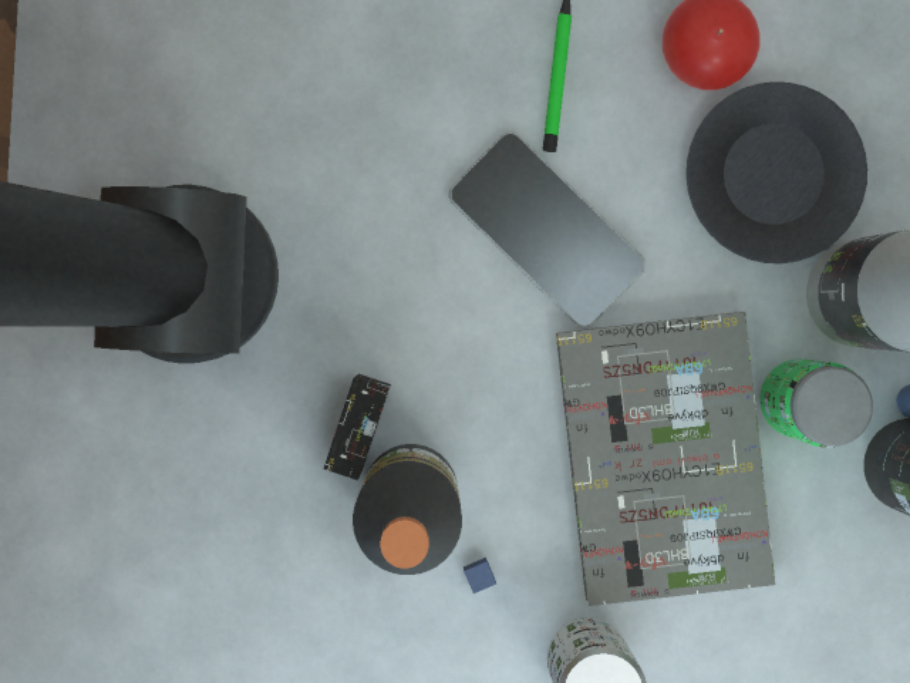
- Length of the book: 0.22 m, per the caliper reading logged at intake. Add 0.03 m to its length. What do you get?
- 0.25 m
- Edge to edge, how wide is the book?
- 0.15 m
